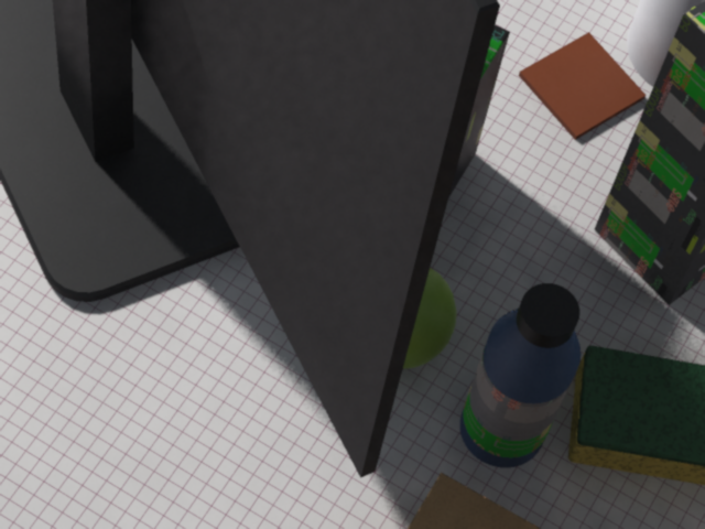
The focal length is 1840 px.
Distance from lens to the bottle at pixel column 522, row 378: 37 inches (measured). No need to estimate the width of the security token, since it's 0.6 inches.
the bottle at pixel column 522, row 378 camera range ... 37 inches
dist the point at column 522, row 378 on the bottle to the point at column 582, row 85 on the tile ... 11.2 inches
